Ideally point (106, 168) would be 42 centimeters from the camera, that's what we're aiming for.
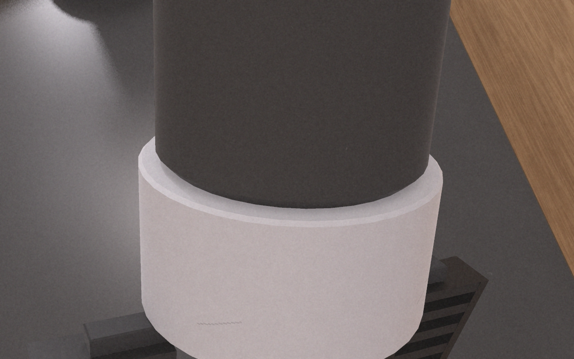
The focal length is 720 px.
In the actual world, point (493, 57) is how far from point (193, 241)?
93.9 centimeters
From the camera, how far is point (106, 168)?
48.3 centimeters
